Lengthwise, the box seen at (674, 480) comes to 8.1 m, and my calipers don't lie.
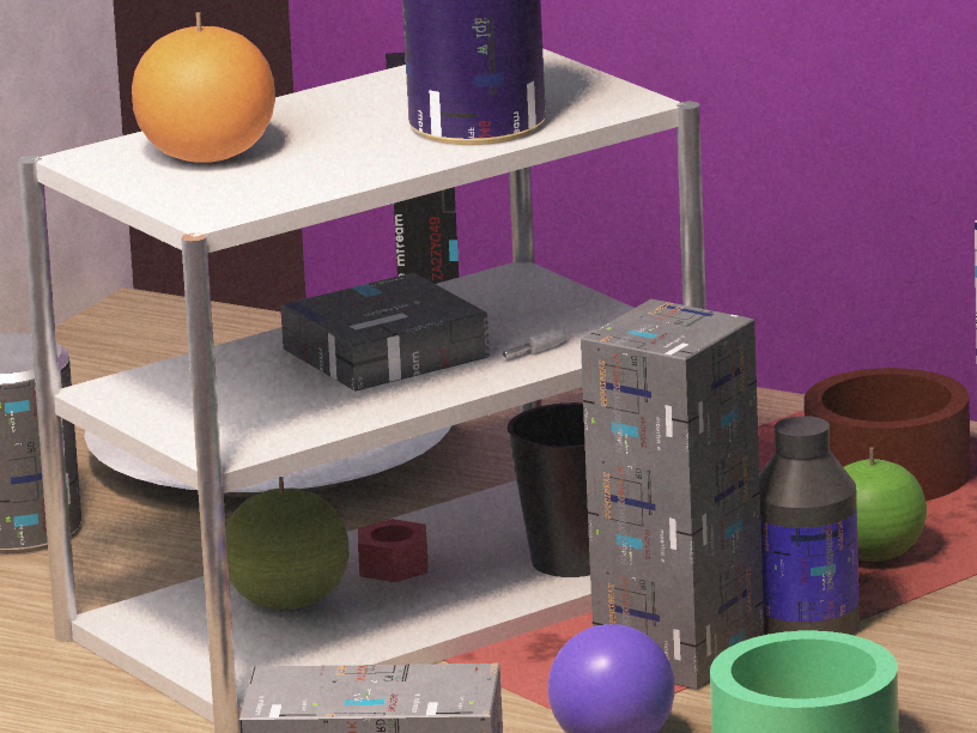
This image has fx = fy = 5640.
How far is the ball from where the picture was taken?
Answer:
~2.92 m
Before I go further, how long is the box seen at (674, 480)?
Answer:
That 8.1 m doesn't fit this picture. I'd estimate 0.21 m.
